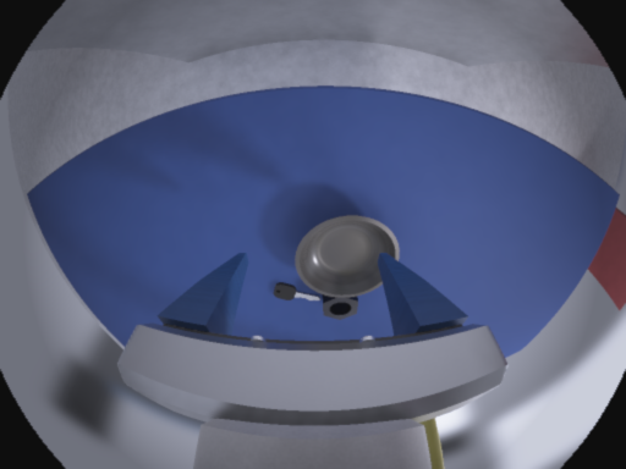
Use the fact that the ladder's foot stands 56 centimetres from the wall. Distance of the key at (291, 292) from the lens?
Close to 19.3 centimetres.
